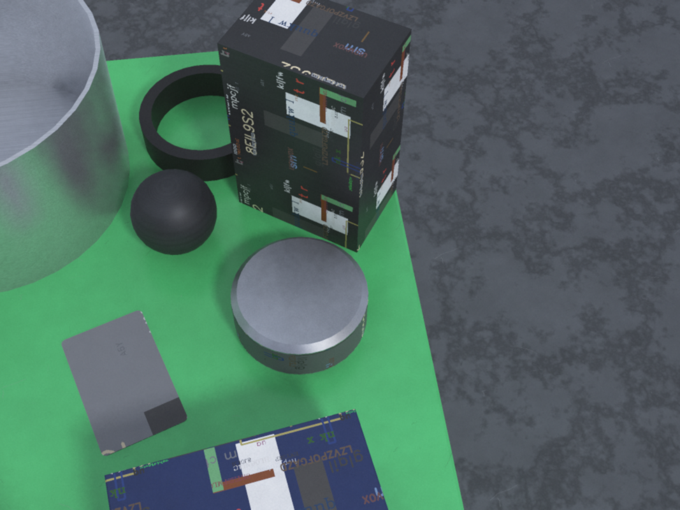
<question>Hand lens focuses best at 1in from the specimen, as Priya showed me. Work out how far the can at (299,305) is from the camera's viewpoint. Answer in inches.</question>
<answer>about 21.3in</answer>
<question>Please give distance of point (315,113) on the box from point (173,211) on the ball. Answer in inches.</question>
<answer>about 4.6in</answer>
